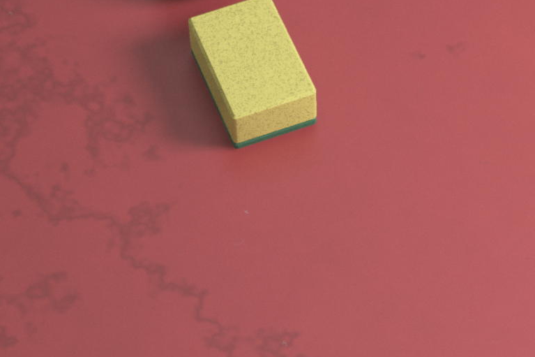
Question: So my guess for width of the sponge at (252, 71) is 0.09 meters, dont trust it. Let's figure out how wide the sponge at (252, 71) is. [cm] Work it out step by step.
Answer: Depth ≈ 127.8 cm
Edge pixels: (209, 90), (296, 51)
Apparent span = √((296 − 209)² + (90 − 51)²) = 95 px
Focal length ≈ 1900 px
True span = depth × apparent span / focal length = 127.8 × 95 / 1900 = 6.4 cm
